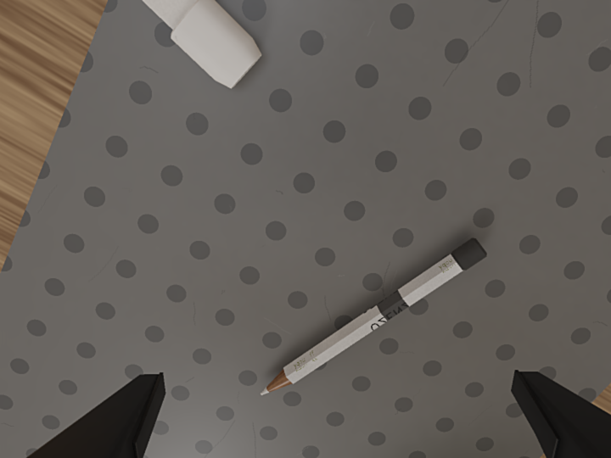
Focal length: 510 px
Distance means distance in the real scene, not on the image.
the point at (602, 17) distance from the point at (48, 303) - 9.7 inches
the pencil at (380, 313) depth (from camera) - 8.4 inches
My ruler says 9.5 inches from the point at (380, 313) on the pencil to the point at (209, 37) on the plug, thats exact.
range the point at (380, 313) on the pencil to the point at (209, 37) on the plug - 9.5 inches
